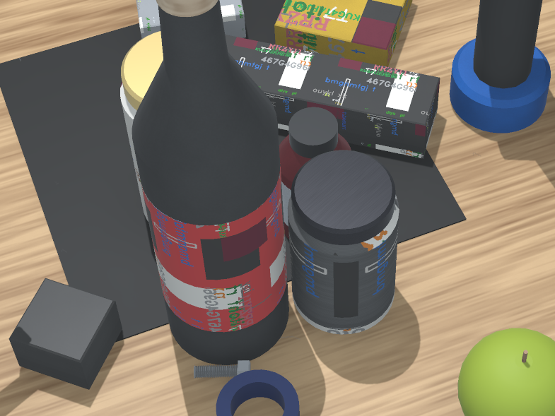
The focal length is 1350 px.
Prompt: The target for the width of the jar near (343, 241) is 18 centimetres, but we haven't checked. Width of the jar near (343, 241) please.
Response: About 6.2 centimetres across.

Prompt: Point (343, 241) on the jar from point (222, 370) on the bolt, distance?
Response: Estimated: 12.5 centimetres.

